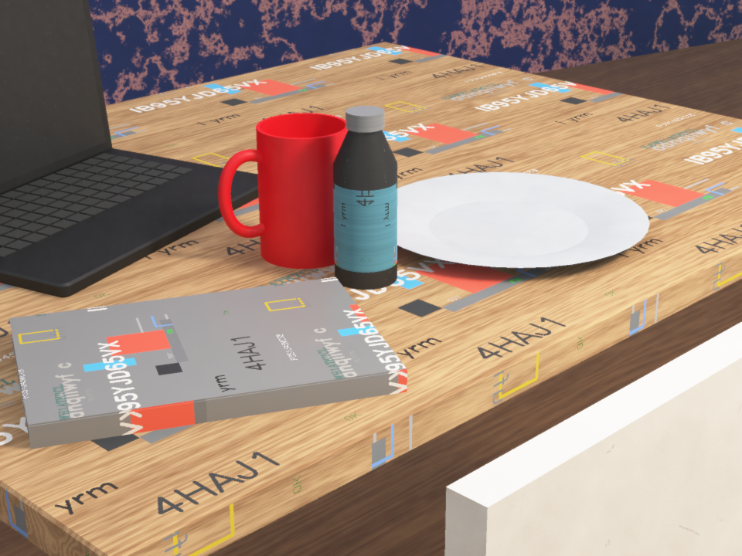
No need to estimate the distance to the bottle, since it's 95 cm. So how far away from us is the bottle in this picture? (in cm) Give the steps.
Distance from the camera ~ 95.0 cm, as given
There's nothing to calculate: the depth is 95.0 cm.
